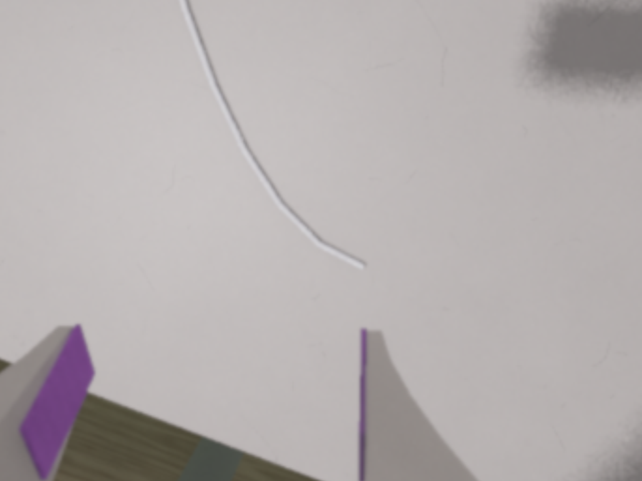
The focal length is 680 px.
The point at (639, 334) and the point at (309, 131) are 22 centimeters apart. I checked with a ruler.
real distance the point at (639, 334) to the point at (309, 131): 22 centimeters
